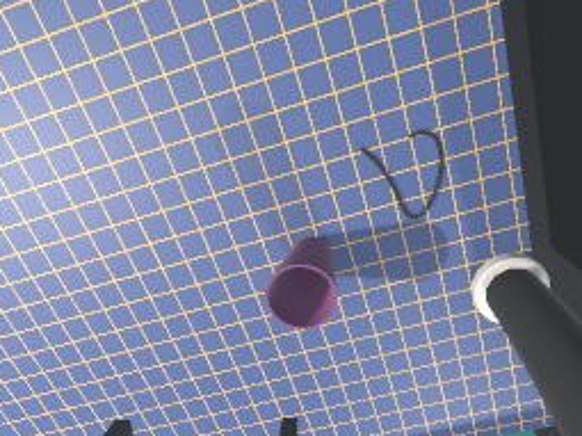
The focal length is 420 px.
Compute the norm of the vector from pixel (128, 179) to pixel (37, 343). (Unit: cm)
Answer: 28.1 centimetres.
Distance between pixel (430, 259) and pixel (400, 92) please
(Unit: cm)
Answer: 19.3 centimetres.
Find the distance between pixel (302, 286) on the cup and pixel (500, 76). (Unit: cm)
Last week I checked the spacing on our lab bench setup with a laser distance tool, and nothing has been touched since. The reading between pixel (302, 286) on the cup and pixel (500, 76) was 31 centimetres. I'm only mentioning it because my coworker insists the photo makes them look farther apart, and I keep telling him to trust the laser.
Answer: 31 centimetres.
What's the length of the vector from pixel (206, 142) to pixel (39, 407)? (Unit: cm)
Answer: 47.6 centimetres.
